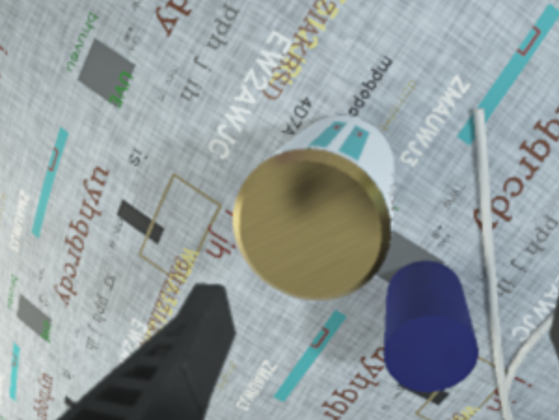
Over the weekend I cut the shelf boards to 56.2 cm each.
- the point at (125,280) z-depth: 37 cm
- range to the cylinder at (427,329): 23.7 cm
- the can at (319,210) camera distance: 17.9 cm
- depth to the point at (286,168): 17.7 cm
